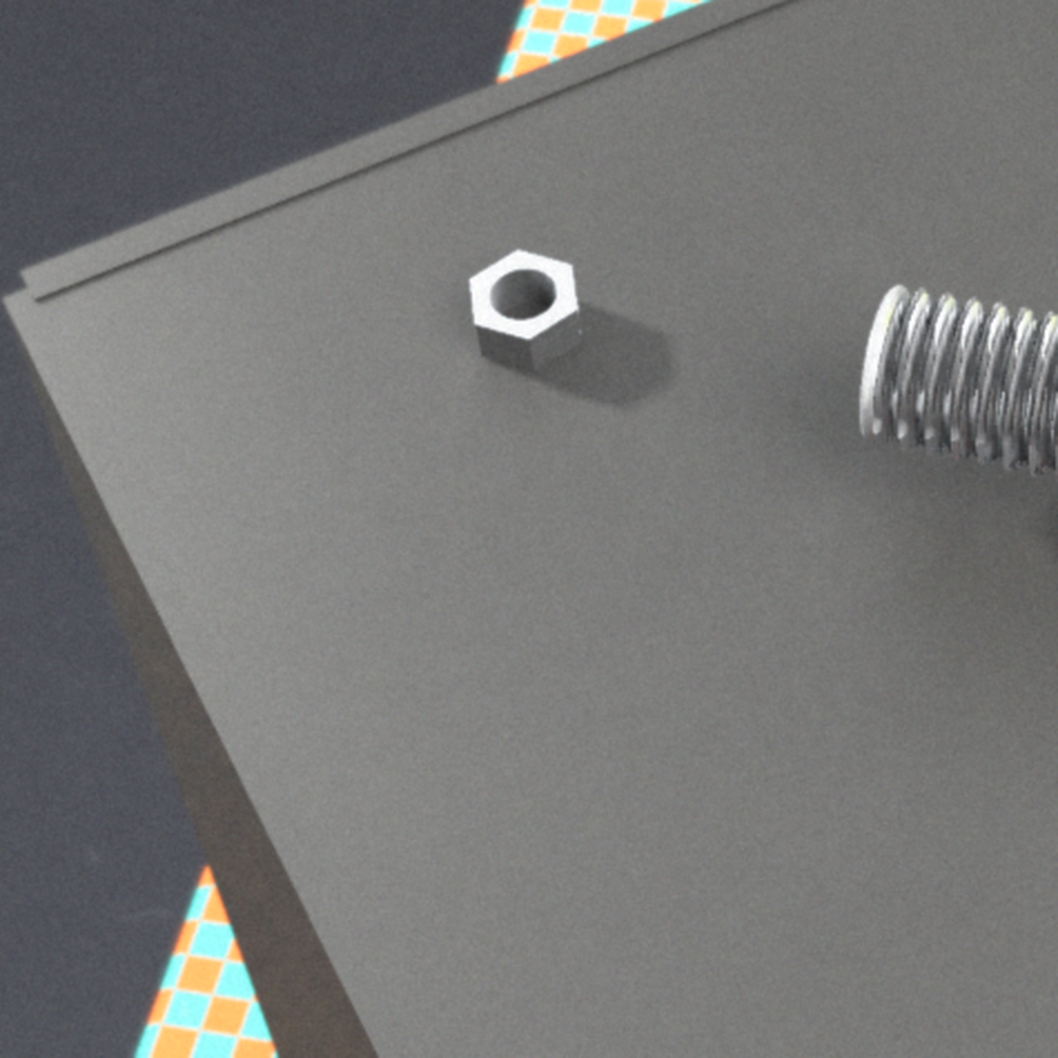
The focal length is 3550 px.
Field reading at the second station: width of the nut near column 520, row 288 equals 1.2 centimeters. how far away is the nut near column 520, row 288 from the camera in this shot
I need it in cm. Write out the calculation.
Physical span ≈ 1.2 cm (from the question)
Endpoints: (474, 317), (576, 304)
Span in the image = √((576 − 474)² + (317 − 304)²) = 103 px
Distance from the camera = focal length × physical span / span in the image = 3550 × 1.2 / 103 = 41.4 cm
